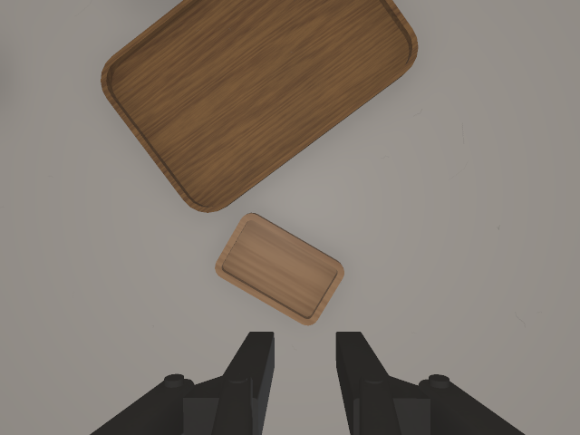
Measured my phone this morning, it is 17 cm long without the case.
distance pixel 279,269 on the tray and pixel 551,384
Just about 29.8 cm.
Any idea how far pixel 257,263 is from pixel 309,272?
The distance is about 5.2 cm.
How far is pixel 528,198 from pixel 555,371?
Estimated: 17.7 cm.
